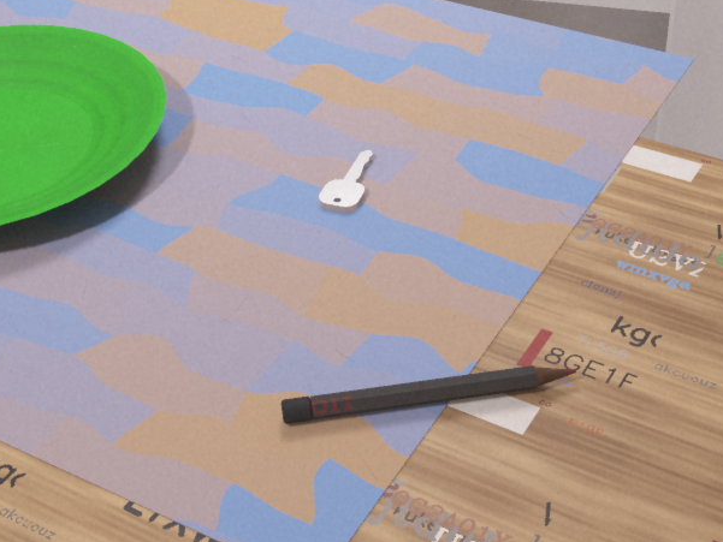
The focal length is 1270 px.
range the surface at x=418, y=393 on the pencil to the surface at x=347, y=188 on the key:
15 cm.
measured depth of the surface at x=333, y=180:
63 cm.
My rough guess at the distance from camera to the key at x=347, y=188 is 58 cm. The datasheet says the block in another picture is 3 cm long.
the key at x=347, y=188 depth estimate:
62 cm.
